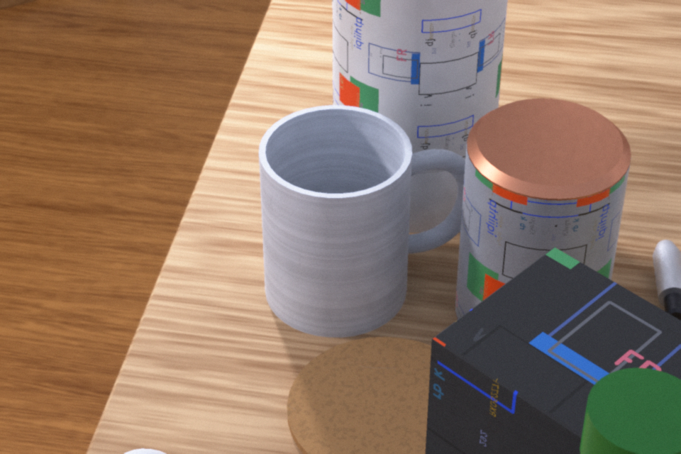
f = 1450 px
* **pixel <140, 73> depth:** 201.2 cm
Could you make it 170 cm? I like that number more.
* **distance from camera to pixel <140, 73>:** 201.2 cm
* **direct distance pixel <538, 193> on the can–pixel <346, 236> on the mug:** 9.6 cm
